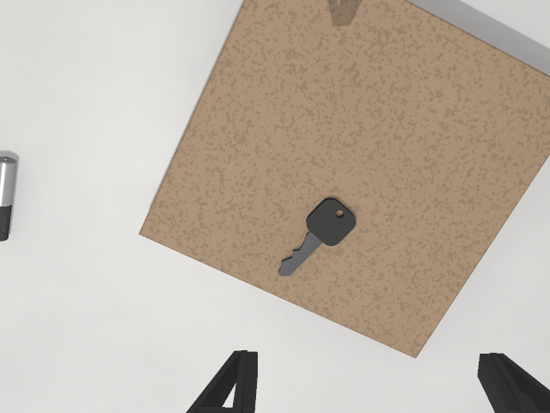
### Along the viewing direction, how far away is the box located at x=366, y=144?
30.8 cm.

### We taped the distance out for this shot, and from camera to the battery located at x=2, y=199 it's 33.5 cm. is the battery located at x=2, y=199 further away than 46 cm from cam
No.

